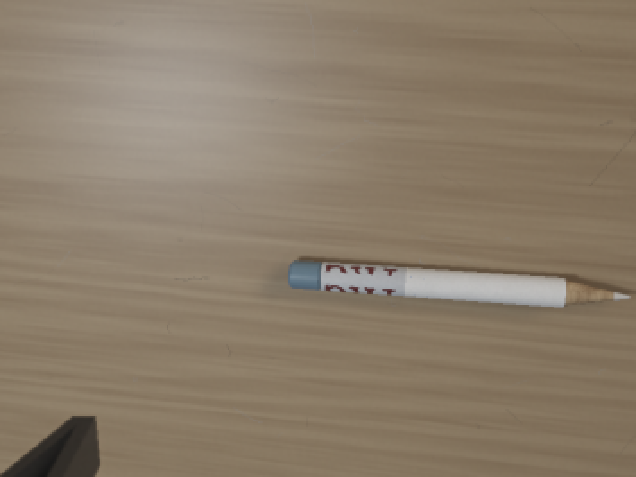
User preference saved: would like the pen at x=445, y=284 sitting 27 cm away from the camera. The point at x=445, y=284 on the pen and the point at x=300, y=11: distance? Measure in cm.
10
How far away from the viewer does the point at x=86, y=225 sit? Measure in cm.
31
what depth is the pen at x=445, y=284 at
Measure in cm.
28
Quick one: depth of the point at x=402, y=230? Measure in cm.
29
